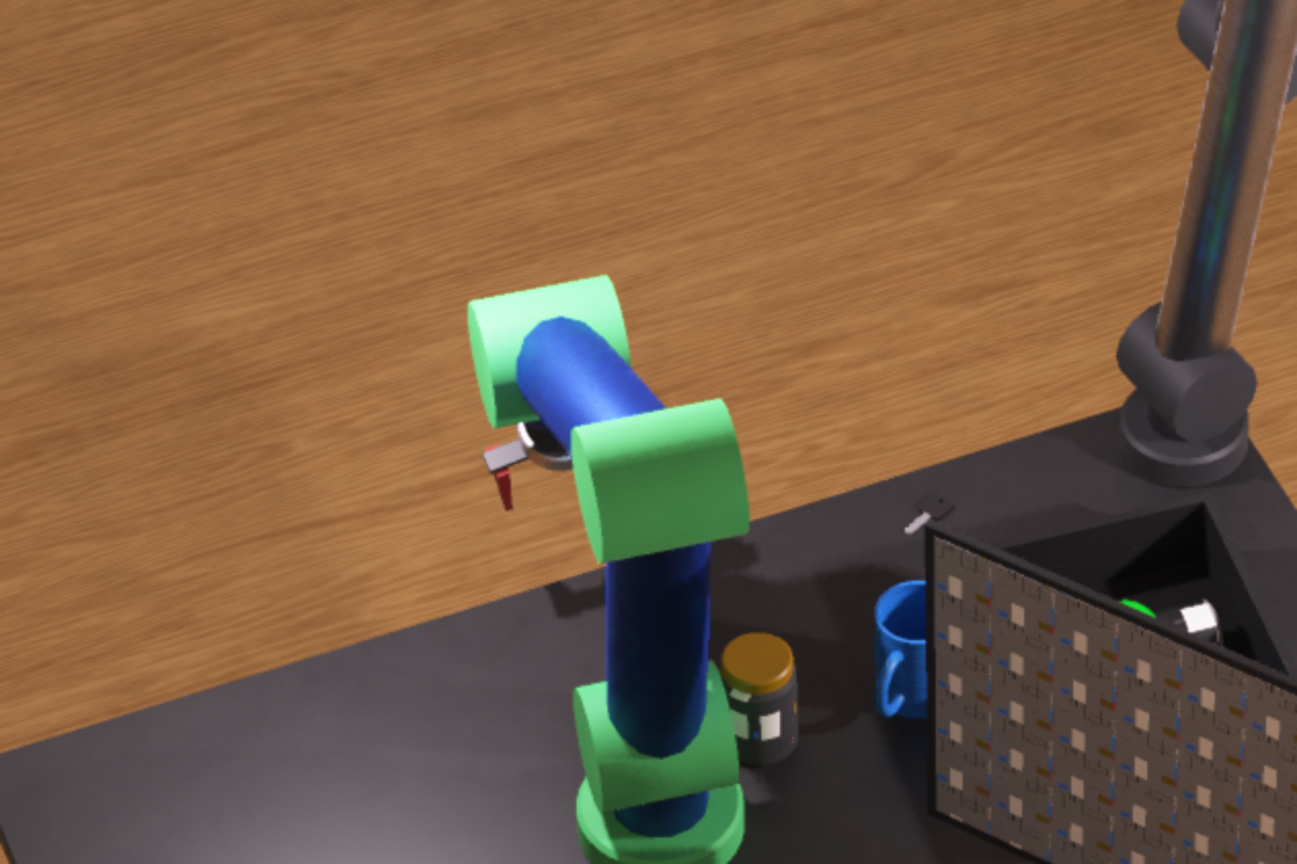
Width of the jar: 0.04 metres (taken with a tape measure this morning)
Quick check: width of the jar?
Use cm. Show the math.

Physical size ≈ 4.0 cm, as given
No estimate is needed, so the answer is 4.0 cm.
